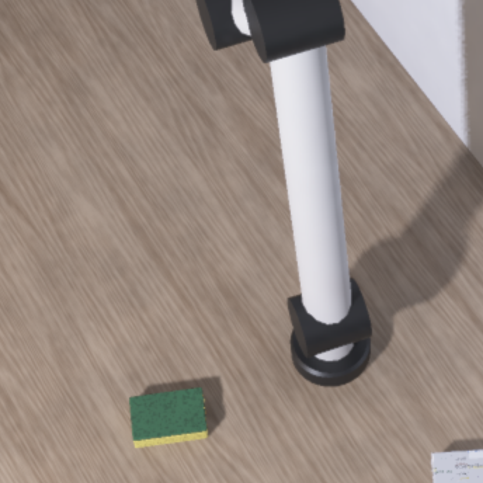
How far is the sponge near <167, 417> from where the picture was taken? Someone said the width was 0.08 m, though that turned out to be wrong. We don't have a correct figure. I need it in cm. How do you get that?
Actual span ≈ 9.3 cm
Opposite edges: (130, 422), (204, 412)
Span in the image = √((204 - 130)² + (422 - 412)²) = 75 px
Focal length ≈ 1760 px
Depth = focal length × actual span / span in the image = 1760 × 9.3 / 75 = 218.2 cm
